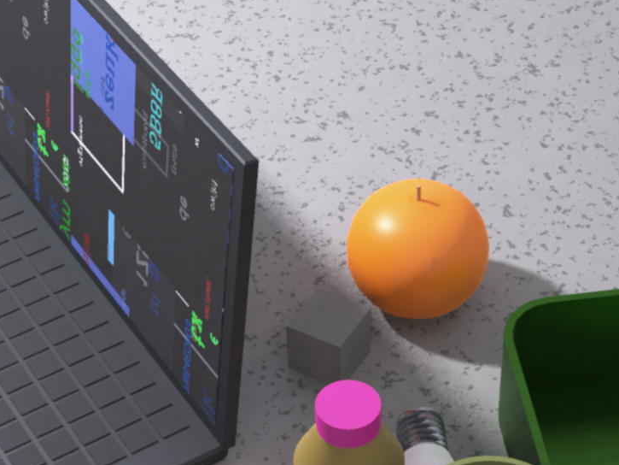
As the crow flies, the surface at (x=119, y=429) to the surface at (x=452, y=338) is 199 millimetres.
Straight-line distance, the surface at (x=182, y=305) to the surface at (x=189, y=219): 60 millimetres.
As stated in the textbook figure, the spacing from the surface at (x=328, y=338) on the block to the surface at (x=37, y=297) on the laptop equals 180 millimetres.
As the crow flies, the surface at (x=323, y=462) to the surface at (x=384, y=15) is 504 millimetres.
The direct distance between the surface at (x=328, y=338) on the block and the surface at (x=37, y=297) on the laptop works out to 180 millimetres.
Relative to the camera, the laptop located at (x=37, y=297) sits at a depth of 1009 millimetres.
